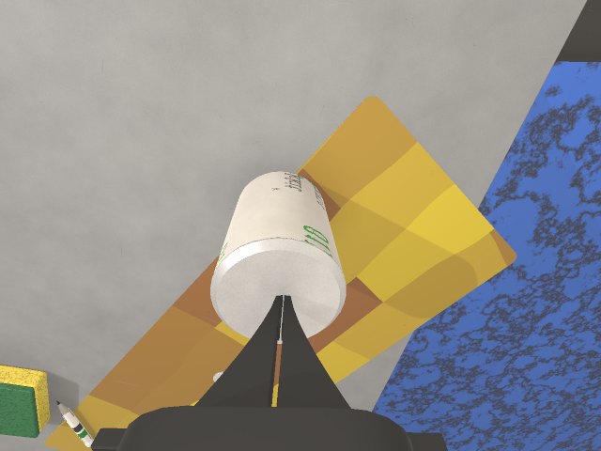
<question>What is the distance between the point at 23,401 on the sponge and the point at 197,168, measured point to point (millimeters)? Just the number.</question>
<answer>334</answer>
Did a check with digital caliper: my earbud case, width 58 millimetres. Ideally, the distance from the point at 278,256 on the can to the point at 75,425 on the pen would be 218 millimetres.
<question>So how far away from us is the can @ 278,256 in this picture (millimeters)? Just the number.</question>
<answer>147</answer>
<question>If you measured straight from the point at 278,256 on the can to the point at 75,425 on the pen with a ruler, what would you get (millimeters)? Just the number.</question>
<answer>430</answer>
